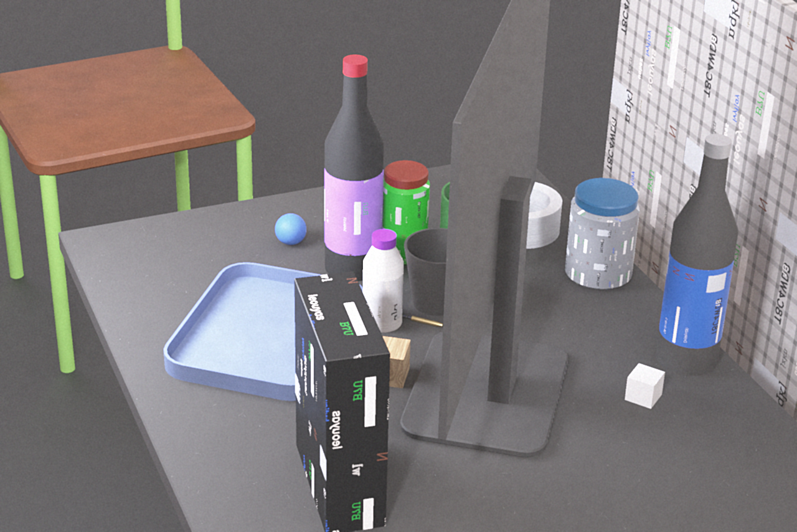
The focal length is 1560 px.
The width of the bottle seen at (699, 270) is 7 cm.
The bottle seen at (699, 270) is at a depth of 172 cm.
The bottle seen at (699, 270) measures 7 cm across.
